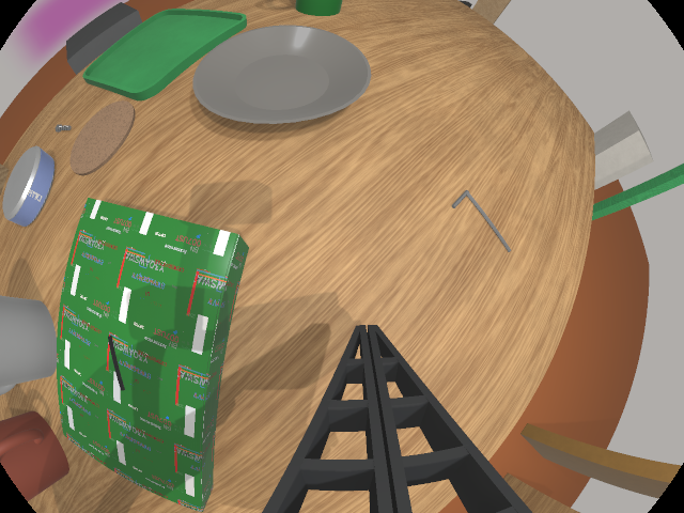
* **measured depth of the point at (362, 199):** 17.6 centimeters
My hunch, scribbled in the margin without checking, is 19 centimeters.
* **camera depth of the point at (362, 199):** 17.6 centimeters
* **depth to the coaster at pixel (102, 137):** 14 centimeters
